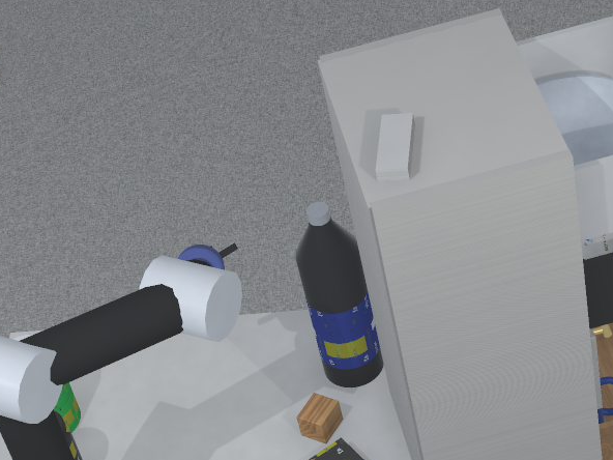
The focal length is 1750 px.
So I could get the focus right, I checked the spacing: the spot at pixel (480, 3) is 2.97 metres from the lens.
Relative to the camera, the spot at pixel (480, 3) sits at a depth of 2.97 metres.
